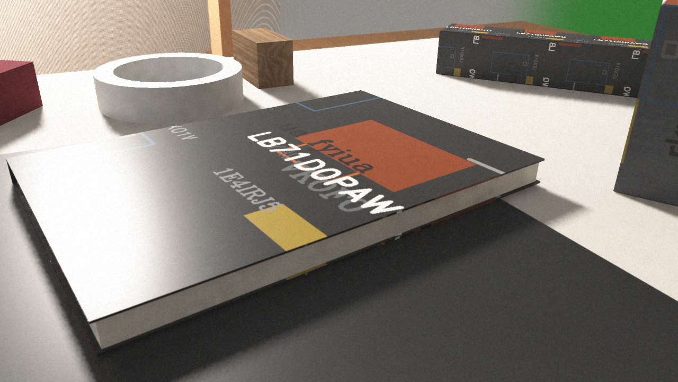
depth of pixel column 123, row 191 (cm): 24
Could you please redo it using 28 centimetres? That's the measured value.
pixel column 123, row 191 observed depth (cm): 28
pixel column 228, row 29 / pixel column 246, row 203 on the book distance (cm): 211.1
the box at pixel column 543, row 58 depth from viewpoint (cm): 52.7
